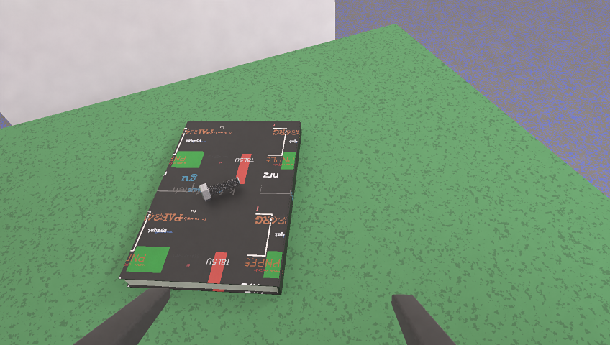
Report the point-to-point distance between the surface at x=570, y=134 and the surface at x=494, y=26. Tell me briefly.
Approximately 879 mm.
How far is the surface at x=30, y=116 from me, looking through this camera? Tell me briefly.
Close to 753 mm.
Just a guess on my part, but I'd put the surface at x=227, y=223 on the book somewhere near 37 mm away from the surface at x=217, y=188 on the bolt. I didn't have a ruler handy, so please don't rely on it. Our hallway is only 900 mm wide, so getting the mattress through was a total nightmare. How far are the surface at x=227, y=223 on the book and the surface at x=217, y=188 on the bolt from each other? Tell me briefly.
Around 38 mm, point to point.
